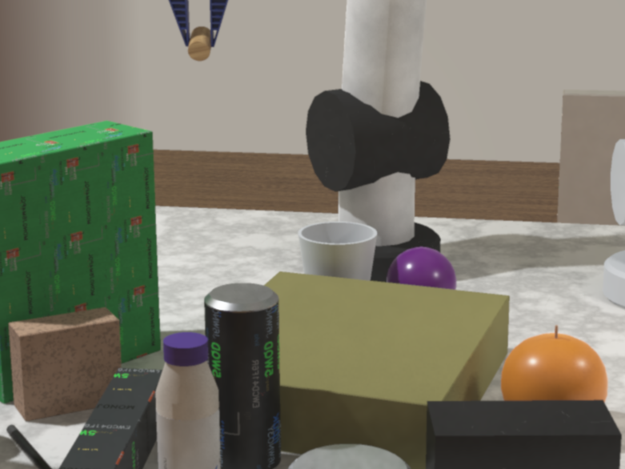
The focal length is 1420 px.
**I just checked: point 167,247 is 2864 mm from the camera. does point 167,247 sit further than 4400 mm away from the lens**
No.

